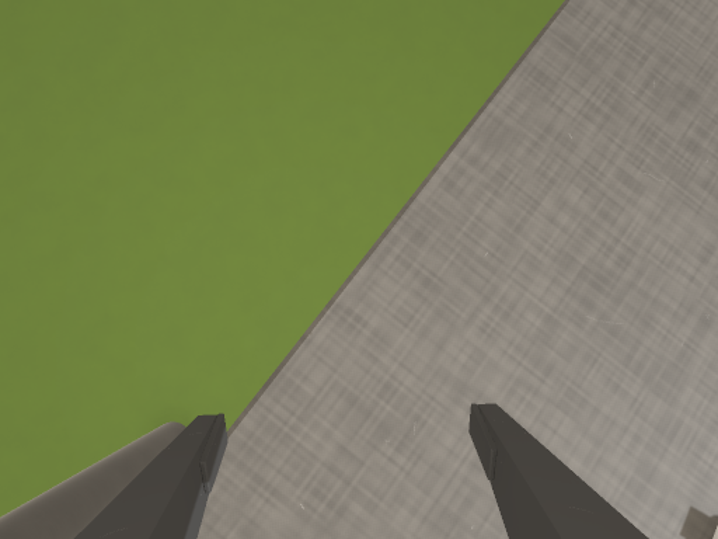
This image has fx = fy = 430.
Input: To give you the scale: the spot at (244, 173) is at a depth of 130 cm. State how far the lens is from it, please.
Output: 130 cm.
